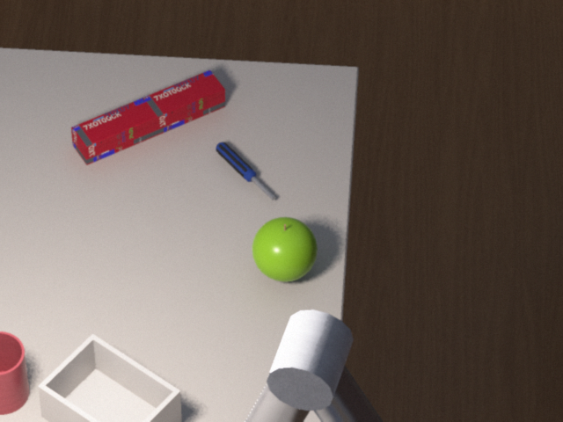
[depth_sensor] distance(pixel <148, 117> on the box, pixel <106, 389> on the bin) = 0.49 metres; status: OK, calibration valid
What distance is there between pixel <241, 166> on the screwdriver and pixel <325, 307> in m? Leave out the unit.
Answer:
0.29
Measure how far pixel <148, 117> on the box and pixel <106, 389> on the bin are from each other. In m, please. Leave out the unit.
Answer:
0.49
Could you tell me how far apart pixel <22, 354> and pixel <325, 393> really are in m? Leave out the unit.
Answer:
0.63
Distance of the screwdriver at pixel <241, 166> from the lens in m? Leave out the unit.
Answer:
3.72
